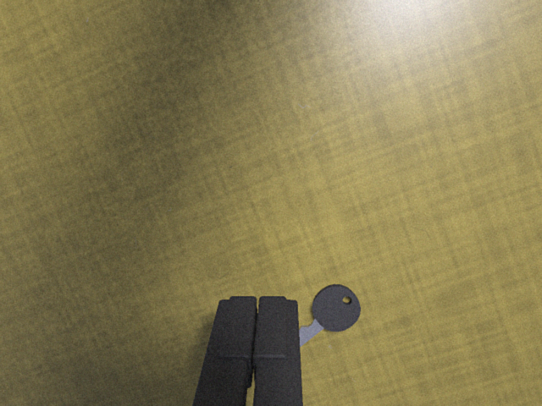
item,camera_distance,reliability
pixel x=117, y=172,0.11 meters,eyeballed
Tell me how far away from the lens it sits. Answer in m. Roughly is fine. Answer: 0.17 meters.
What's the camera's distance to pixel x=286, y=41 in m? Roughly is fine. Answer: 0.16 meters.
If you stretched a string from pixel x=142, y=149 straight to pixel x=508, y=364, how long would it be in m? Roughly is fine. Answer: 0.19 meters.
